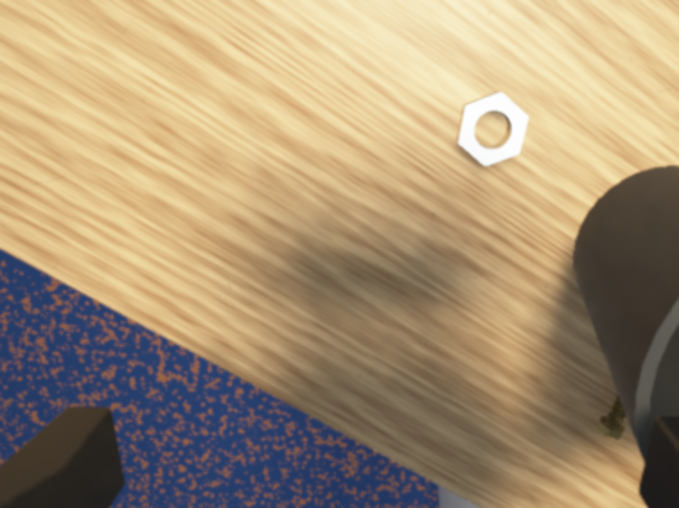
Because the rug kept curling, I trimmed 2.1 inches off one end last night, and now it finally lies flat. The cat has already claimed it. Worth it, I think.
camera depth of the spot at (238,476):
39.4 inches
